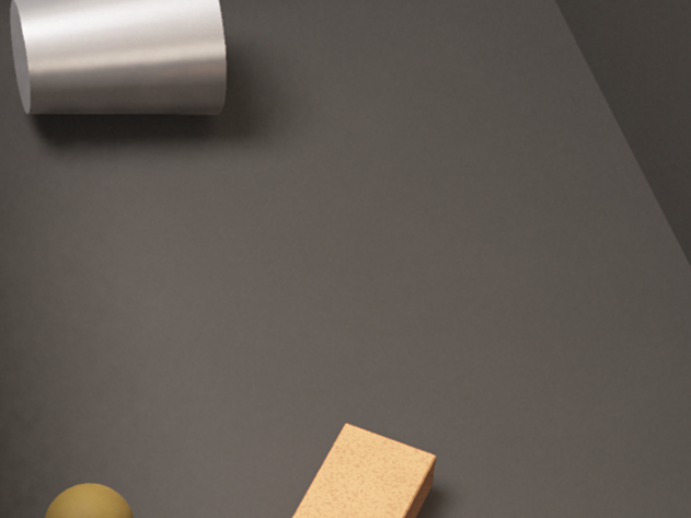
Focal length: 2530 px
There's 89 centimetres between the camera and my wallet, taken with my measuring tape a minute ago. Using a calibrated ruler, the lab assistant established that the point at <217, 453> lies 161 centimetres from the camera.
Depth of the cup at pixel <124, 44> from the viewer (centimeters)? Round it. 175 centimetres
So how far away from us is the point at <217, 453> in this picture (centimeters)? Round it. 161 centimetres
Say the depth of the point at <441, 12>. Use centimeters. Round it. 194 centimetres
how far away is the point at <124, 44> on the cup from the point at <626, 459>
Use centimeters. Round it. 45 centimetres
